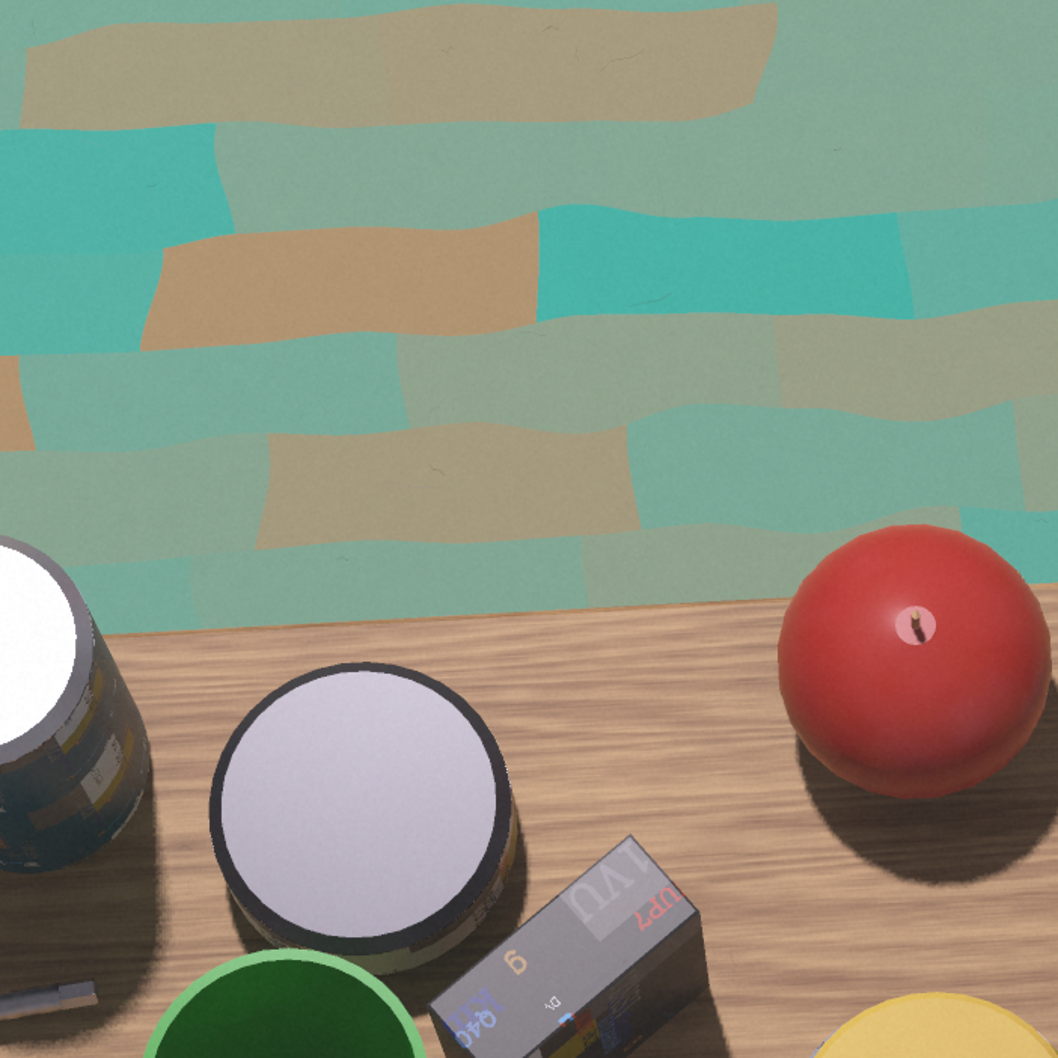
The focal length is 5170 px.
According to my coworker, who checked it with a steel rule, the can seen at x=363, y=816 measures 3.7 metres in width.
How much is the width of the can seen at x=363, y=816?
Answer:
That 3.7 metres doesn't fit this picture. I'd estimate 0.1 metres.
